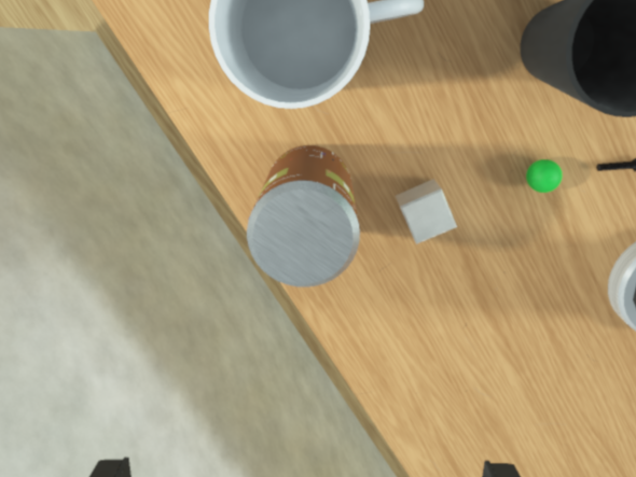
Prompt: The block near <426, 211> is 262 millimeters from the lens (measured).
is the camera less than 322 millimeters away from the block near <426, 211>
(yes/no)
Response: Yes

